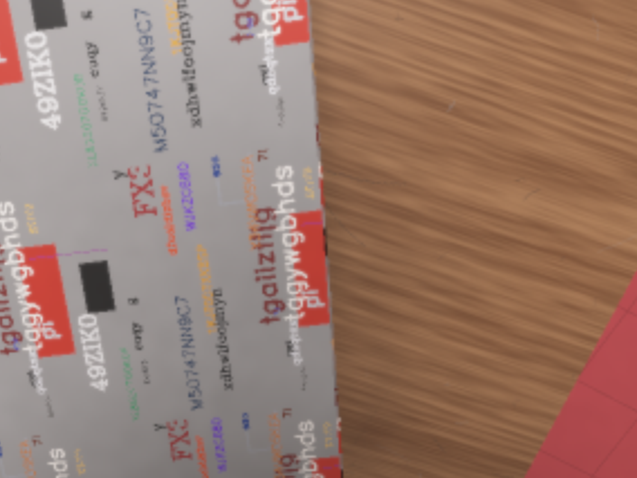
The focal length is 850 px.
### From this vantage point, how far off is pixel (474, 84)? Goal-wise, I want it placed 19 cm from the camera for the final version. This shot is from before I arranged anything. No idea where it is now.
It's roughly 26.6 cm from the lens.

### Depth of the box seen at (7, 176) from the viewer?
It's about 20.8 cm away.

